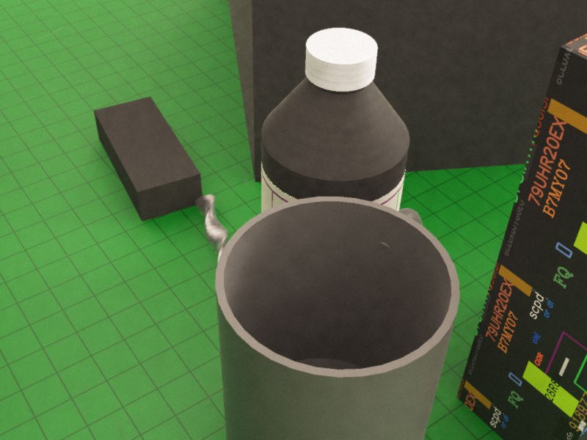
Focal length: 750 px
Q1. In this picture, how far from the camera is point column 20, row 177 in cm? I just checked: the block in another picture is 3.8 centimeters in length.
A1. 48.1

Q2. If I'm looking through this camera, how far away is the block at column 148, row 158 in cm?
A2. 46

